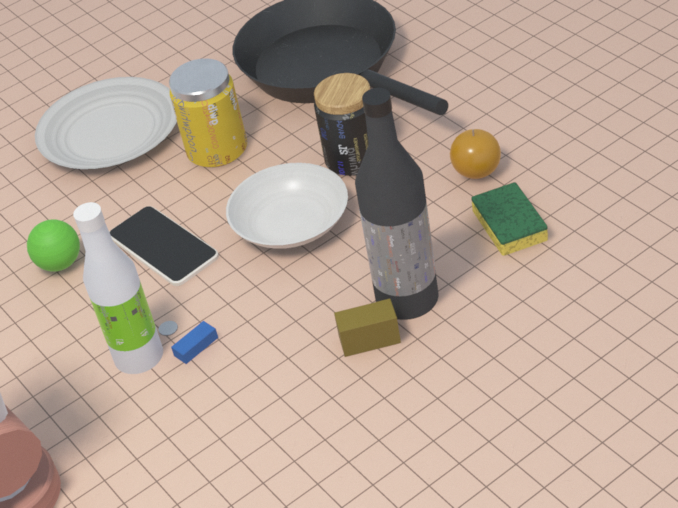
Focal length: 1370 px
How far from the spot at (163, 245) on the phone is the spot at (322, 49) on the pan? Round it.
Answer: 0.4 m
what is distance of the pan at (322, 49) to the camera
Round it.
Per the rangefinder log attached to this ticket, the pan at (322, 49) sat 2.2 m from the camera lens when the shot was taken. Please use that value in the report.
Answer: 2.2 m
